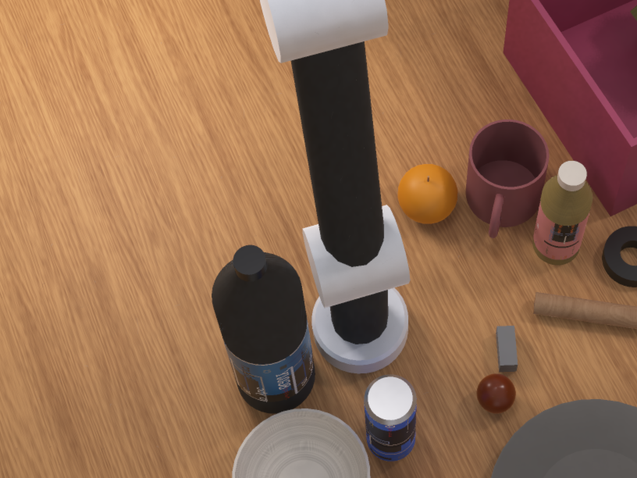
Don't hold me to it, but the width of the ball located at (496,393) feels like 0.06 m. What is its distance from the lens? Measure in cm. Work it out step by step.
Real size ≈ 4.1 cm
Opposite edges: (482, 379), (510, 407)
Size in pixels = √((510 − 482)² + (407 − 379)²) = 40 px
Focal length ≈ 1370 px
Depth = focal length × real size ÷ size in pixels = 1370 × 4.1 ÷ 40 = 140.4 cm
